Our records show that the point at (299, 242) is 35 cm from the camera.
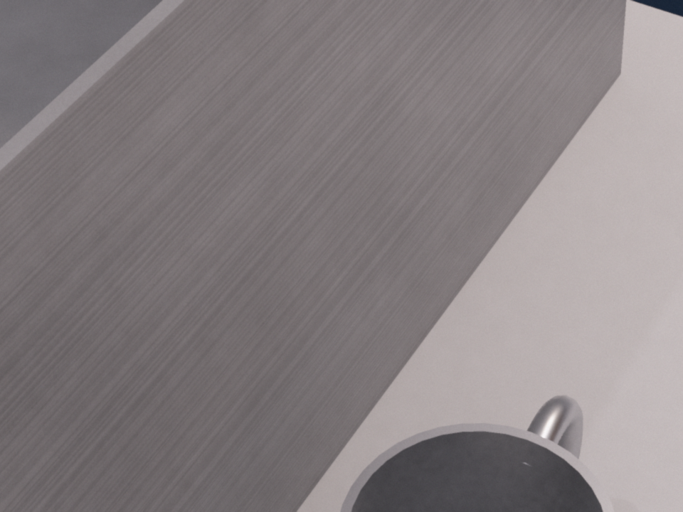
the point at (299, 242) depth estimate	35 cm
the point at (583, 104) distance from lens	49.2 cm
